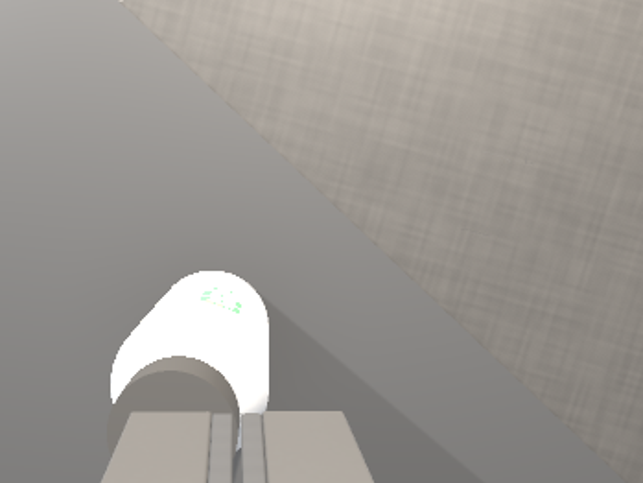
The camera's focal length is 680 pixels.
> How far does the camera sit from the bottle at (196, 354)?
Around 16.8 centimeters
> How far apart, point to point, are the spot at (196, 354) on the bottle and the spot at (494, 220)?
Around 14.7 centimeters
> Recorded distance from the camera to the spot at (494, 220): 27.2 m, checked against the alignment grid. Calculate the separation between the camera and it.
27.2 m can't be right. It looks like about 27.2 centimeters.
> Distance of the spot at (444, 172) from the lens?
Around 26.9 centimeters
